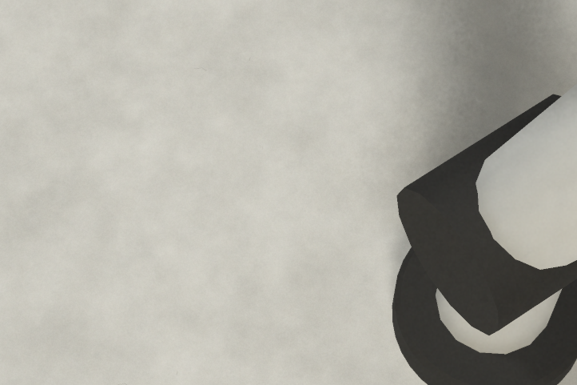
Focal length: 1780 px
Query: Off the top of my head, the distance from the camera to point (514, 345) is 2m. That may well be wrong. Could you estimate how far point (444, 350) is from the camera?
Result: 1.157m
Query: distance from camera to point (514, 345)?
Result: 1.145m
